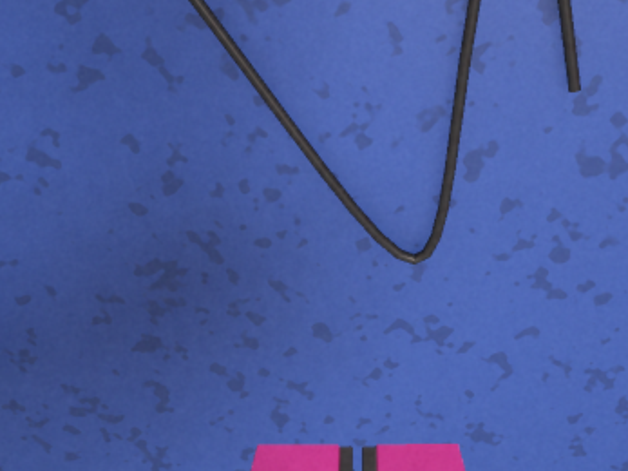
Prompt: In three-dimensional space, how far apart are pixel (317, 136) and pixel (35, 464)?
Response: 201 millimetres

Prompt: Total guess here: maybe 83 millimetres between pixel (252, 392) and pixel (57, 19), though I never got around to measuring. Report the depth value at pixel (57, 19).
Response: 271 millimetres

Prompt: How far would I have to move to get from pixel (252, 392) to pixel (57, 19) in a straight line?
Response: 162 millimetres

